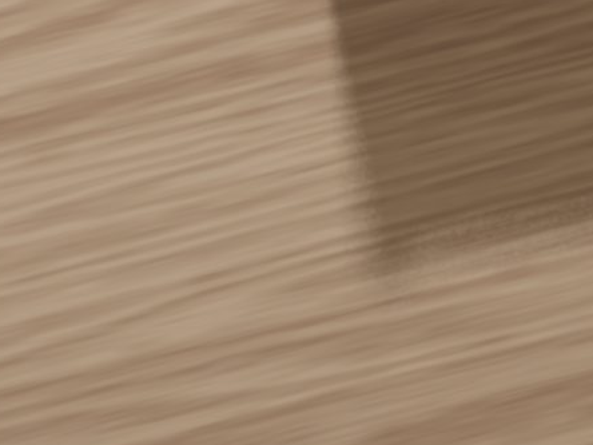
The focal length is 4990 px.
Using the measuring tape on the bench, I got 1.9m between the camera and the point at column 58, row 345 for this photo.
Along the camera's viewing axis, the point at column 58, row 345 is 1.9m out.
